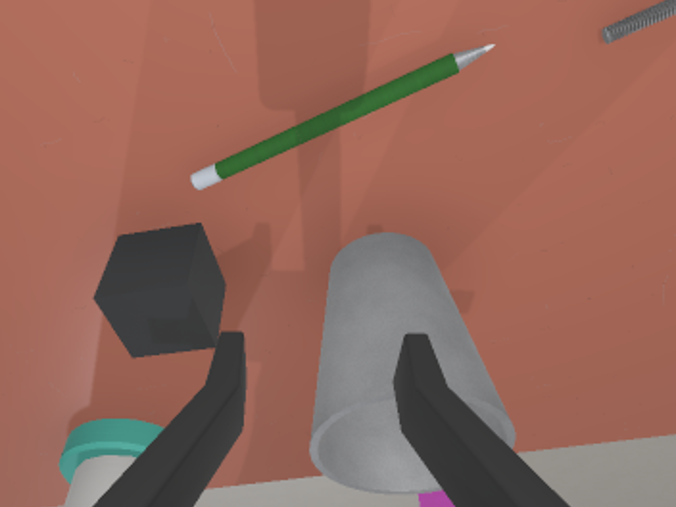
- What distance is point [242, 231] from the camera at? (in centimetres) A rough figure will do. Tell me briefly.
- Depth: 25 centimeters.
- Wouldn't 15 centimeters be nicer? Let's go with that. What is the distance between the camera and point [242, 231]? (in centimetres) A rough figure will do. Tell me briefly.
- That's 25 centimeters.
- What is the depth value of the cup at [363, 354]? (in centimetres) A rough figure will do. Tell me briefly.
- Close to 19 centimeters.
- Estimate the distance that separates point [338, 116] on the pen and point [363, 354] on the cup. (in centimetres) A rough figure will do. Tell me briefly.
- The distance is about 9 centimeters.
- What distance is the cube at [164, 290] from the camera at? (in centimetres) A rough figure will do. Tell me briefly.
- 21 centimeters or so.
